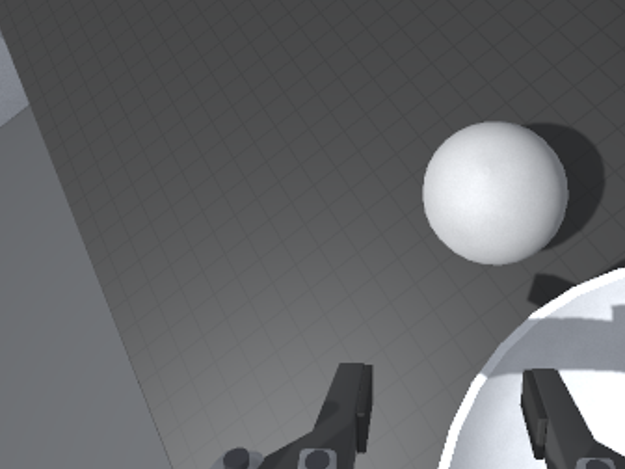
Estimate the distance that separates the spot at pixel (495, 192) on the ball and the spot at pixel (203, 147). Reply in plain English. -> Just about 18 centimeters.
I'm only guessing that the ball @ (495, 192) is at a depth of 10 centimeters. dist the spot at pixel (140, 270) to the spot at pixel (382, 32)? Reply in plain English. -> Around 18 centimeters.
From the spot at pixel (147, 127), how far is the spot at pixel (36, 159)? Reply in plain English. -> Just about 159.7 centimeters.
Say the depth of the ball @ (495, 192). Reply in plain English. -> The camera is 16.2 centimeters from the ball @ (495, 192).
